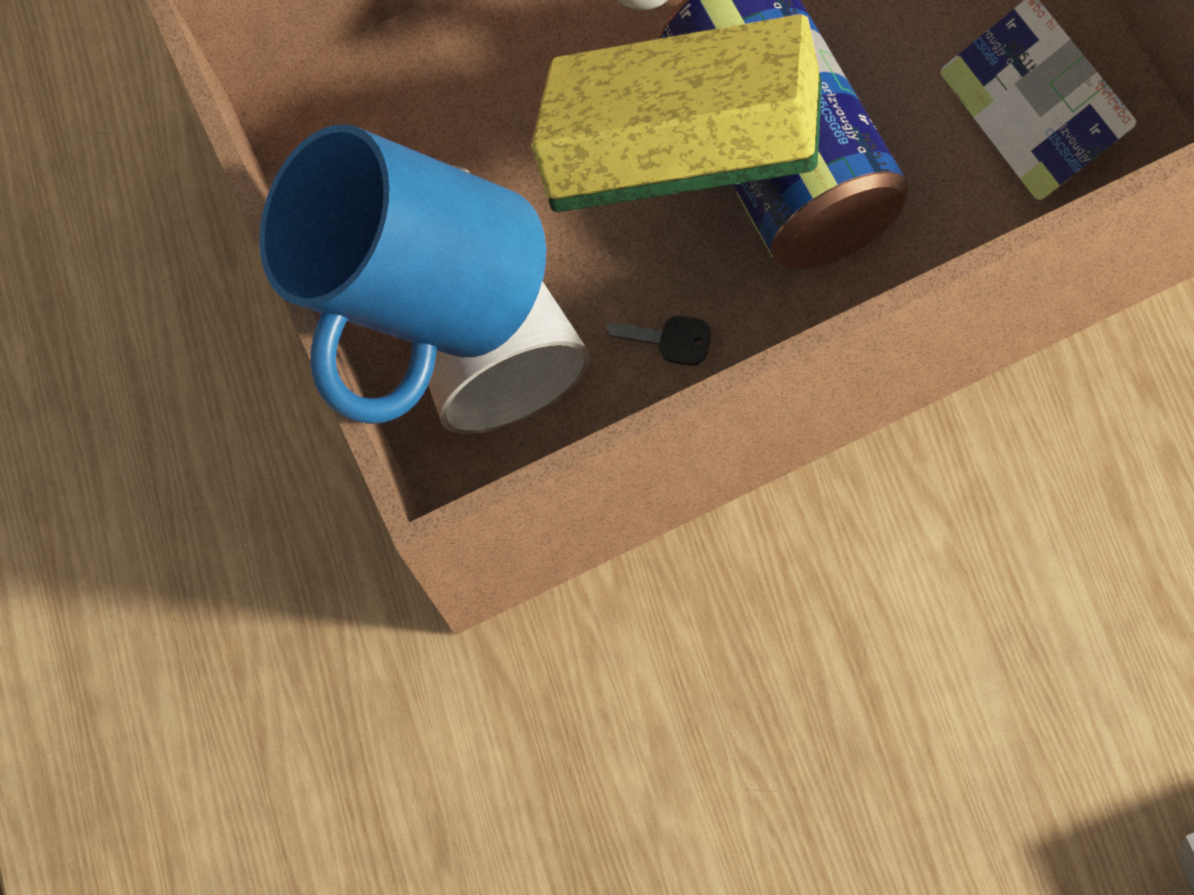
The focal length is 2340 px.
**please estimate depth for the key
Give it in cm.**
103.2 centimeters

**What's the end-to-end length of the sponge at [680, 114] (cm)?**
12.2 centimeters

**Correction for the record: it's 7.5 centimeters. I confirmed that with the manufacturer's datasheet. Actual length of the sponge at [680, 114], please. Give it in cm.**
7.5 centimeters

